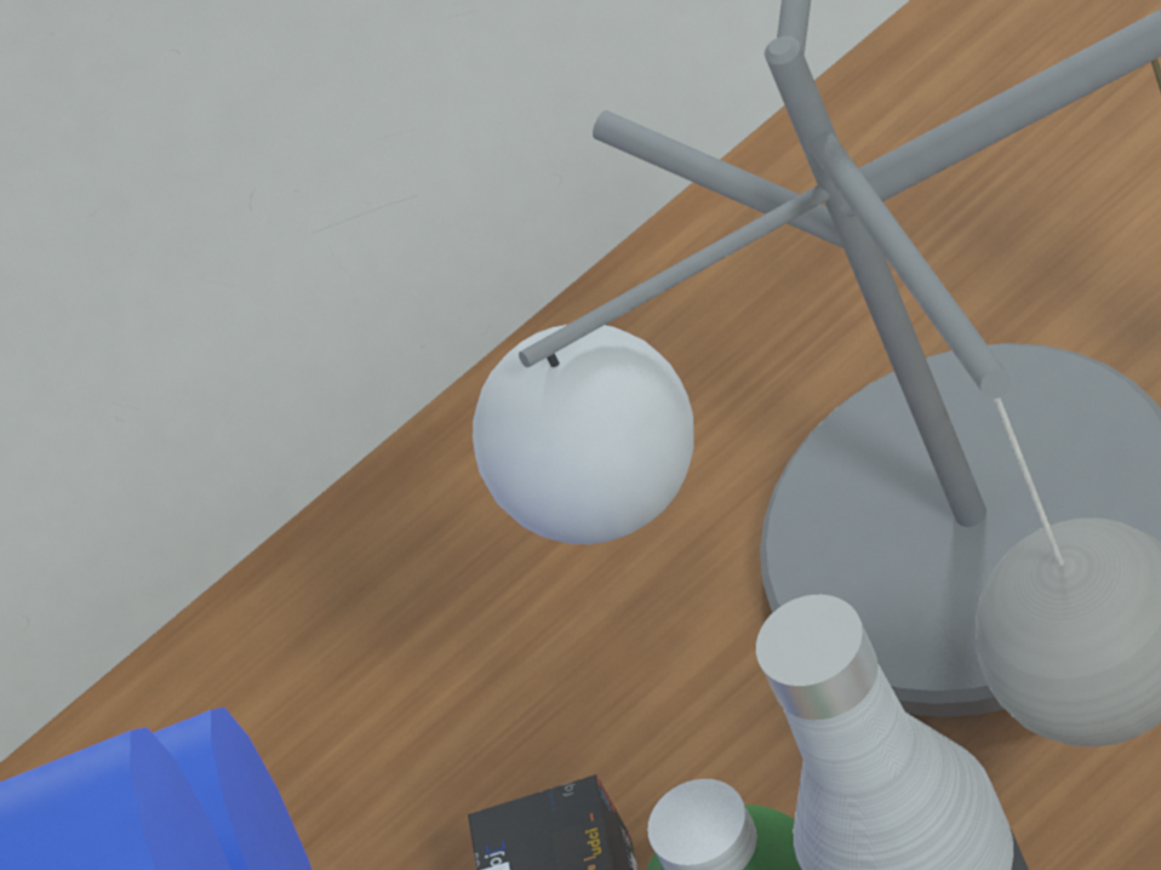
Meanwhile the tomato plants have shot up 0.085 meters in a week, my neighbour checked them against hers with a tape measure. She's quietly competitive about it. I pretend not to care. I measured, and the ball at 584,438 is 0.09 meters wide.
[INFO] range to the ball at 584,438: 1.88 meters
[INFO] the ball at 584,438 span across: 0.09 meters
